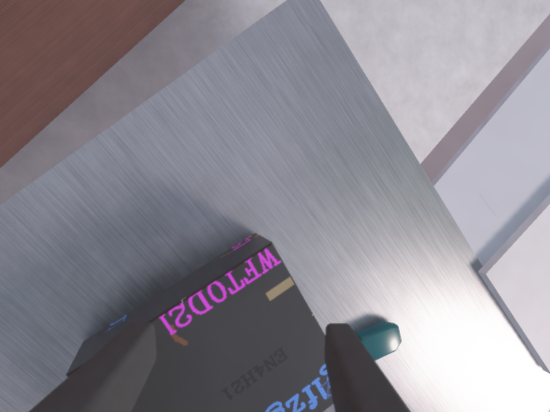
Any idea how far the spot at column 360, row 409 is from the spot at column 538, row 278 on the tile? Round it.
About 0.24 meters
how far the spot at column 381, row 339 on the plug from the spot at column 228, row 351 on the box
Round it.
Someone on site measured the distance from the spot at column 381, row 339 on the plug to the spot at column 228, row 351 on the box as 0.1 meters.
0.1 meters
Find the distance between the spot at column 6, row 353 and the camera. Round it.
About 0.16 meters
